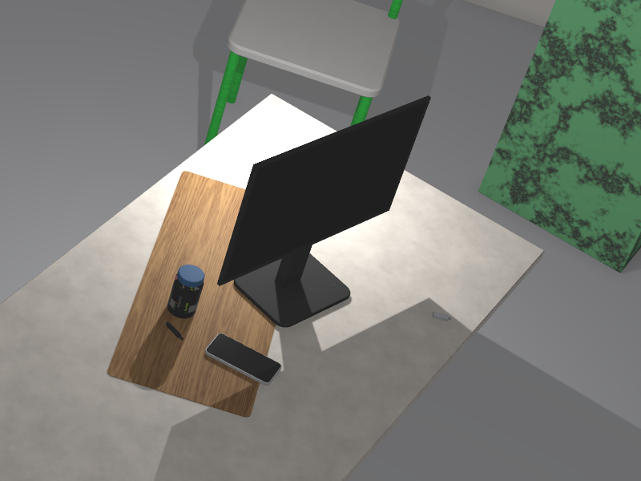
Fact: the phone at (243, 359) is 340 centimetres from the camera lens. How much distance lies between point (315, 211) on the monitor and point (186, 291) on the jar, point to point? 28 centimetres.
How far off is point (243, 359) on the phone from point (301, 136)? 73 centimetres.
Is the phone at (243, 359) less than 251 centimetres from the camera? Nope.
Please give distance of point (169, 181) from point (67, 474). 83 centimetres.
